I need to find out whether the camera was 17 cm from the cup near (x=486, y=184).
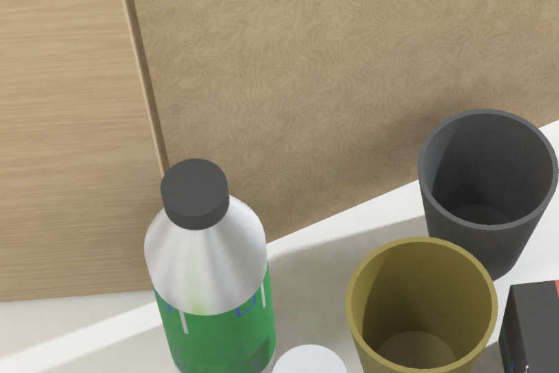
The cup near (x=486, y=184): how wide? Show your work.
Distance ≈ 74.5 cm
Edge pixels: (420, 150), (540, 217)
Size in pixels = √((540 − 420)² + (217 − 150)²) = 137 px
Focal length ≈ 1420 px
Physical size = distance × size in pixels / focal length = 74.5 × 137 / 1420 = 7.2 cm
